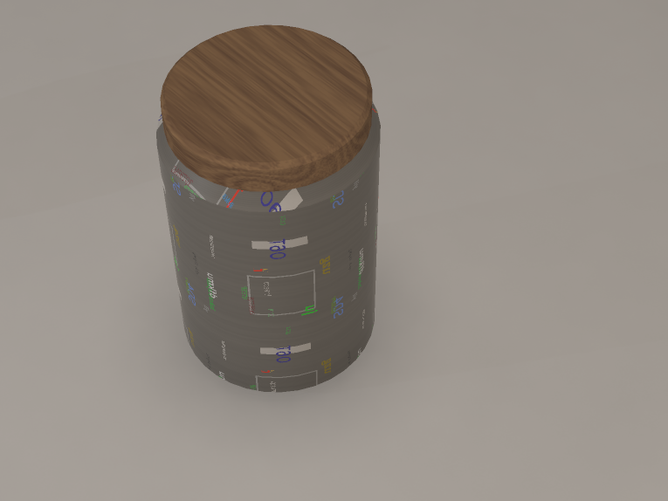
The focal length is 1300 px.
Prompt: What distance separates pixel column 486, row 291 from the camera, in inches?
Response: 23.5 inches

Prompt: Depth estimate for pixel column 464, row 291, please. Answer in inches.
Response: 23.5 inches

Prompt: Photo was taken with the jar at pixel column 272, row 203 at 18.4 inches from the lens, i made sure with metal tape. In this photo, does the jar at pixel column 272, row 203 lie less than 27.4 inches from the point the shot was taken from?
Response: yes

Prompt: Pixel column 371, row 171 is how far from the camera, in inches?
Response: 19.2 inches

